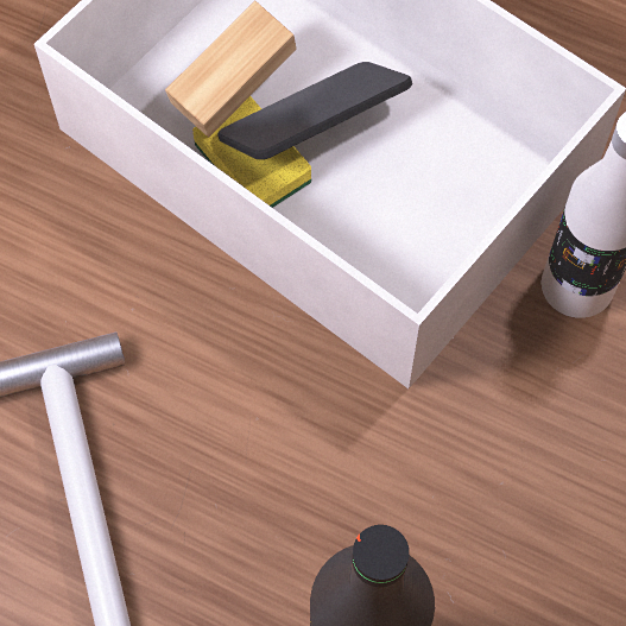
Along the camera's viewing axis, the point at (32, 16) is 124.2 centimeters out.
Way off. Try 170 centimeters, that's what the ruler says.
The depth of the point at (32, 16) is 170 centimeters.
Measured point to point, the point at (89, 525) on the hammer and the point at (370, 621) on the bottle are 41.8 centimeters apart.
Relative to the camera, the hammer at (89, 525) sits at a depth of 138.6 centimeters.
